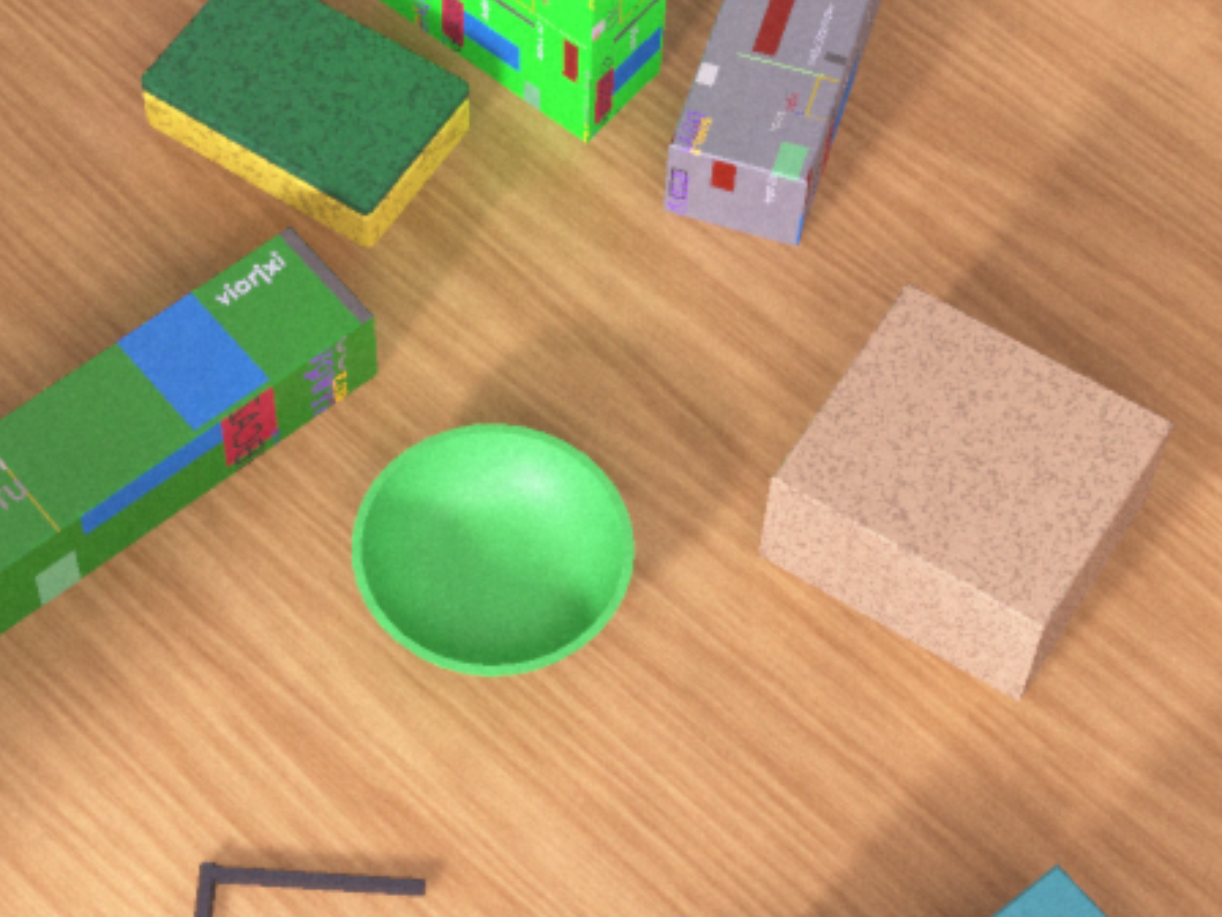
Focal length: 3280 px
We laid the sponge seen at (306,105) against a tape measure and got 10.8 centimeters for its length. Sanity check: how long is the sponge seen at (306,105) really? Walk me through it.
Physical size ≈ 10.8 cm, as given
No estimate is needed, so the answer is 10.8 cm.
